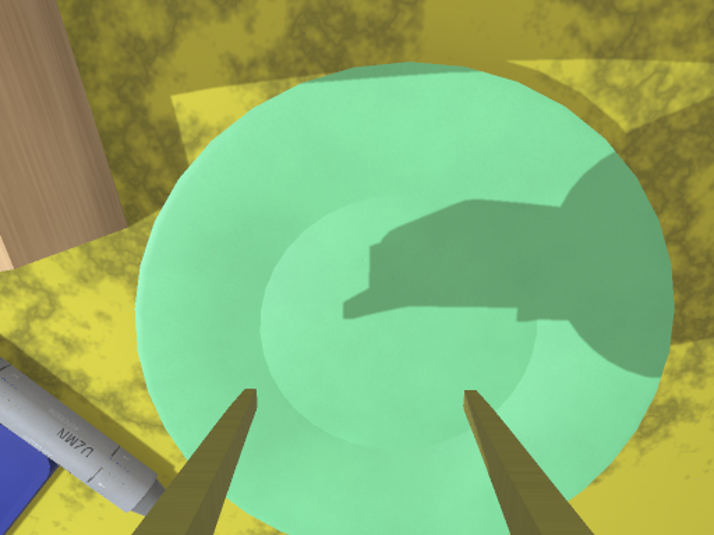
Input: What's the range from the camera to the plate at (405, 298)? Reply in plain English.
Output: Roughly 6.9 inches from the viewpoint.
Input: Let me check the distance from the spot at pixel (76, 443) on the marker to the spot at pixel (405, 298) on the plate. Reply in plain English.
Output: They're about 6 inches apart.
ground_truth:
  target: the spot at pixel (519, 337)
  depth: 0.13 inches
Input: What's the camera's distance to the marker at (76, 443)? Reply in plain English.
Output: It's roughly 7.2 inches from the lens.
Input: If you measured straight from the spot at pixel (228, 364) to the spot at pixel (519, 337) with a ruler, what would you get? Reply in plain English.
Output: The distance is about 4.8 inches.
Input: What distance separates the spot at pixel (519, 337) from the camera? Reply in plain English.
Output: It looks closer to 7.1 inches, so I'd double-check that 0.13 inches.
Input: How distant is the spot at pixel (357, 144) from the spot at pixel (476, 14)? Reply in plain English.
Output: It comes to 2.4 inches.
